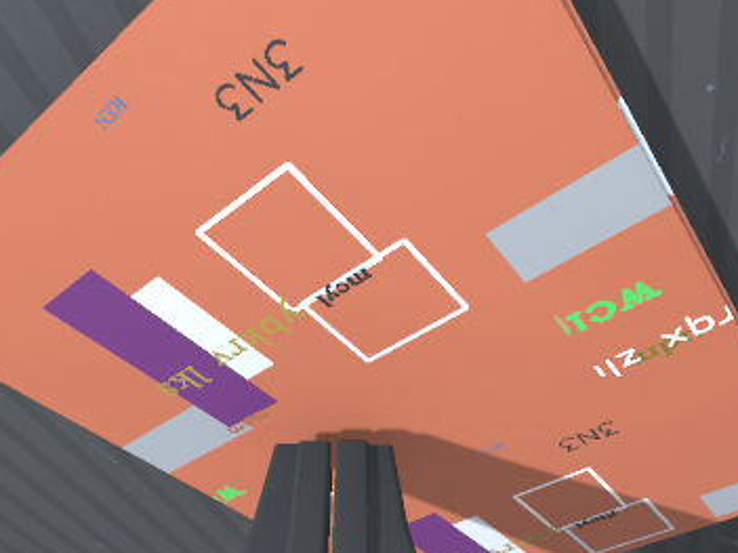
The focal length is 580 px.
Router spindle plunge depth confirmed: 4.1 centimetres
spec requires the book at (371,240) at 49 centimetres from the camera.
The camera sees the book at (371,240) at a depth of 9.1 centimetres.
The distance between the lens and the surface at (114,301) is 9.9 centimetres.
